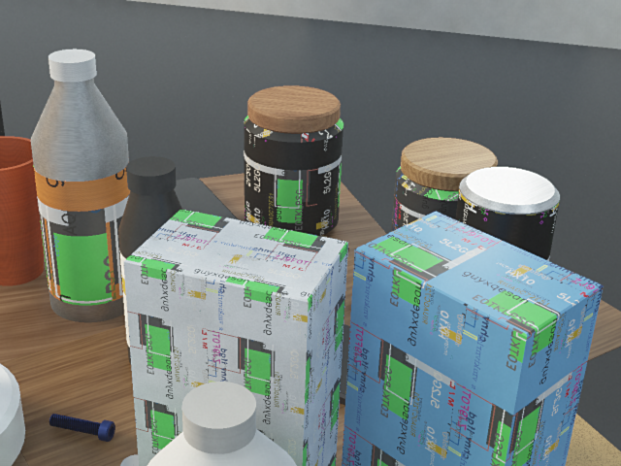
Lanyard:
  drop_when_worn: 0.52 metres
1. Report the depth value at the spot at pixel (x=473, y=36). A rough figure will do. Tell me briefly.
Maybe 4 metres.
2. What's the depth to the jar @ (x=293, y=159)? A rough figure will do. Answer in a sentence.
The depth is 0.74 metres.
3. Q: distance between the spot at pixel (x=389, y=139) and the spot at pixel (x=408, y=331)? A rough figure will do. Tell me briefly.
Looks like 2.54 metres.
